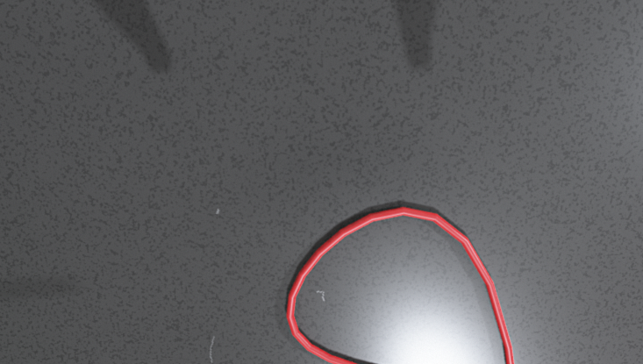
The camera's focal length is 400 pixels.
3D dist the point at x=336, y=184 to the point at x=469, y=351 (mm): 112
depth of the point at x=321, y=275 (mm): 191
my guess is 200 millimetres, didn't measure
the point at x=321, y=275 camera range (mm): 191
